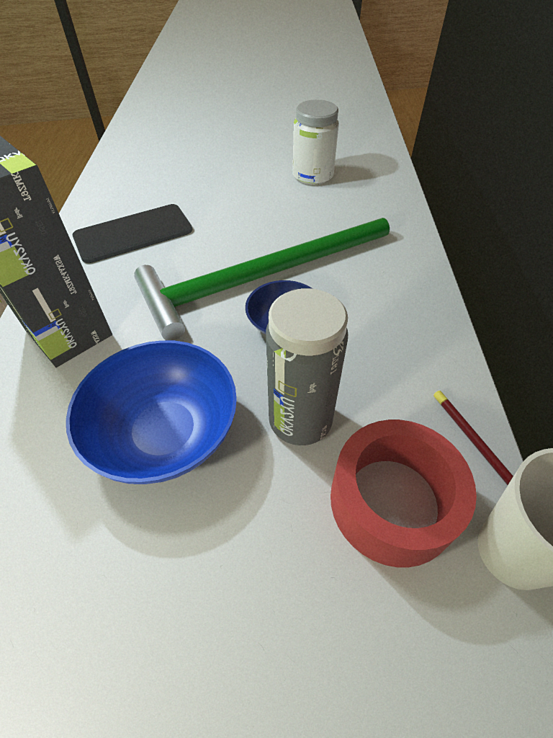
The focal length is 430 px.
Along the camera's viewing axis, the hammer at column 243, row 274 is 52.7 centimetres out.
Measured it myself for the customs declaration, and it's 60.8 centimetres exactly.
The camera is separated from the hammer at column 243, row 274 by 60.8 centimetres.
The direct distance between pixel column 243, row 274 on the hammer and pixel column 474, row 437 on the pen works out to 36.1 centimetres.
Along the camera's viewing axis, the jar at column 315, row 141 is 73.1 centimetres out.
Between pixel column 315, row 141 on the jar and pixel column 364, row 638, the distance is 71.1 centimetres.
